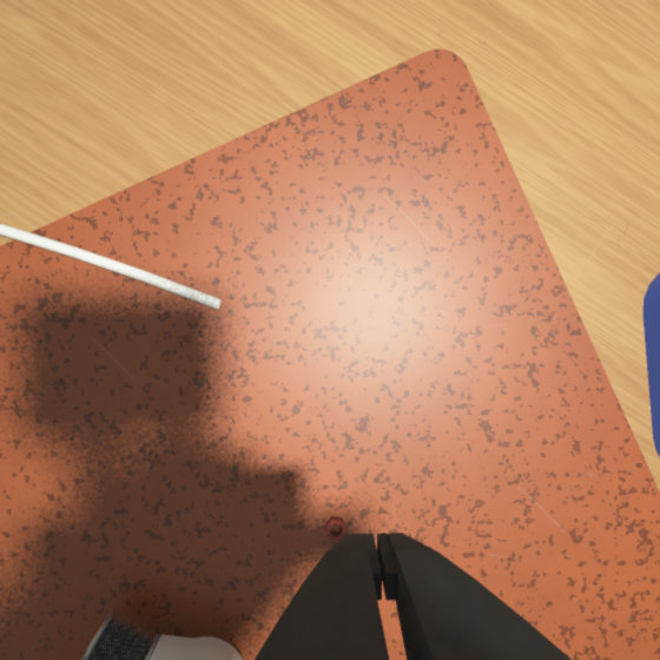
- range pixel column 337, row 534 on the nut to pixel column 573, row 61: 27 cm
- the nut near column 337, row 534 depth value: 27 cm
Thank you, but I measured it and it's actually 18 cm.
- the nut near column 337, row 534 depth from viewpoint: 18 cm
